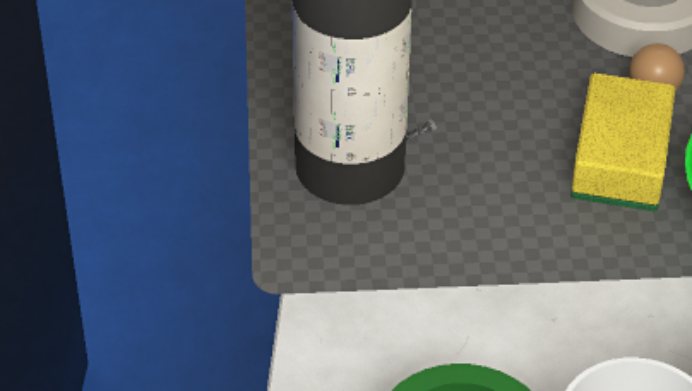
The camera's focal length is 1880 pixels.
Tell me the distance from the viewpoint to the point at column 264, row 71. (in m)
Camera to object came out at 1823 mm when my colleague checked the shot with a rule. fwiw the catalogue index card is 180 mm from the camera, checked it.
It's 1.823 m away.
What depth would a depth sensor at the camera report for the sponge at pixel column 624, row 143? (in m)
Depth: 1.689 m.
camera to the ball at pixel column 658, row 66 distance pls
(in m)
That's 1.762 m.
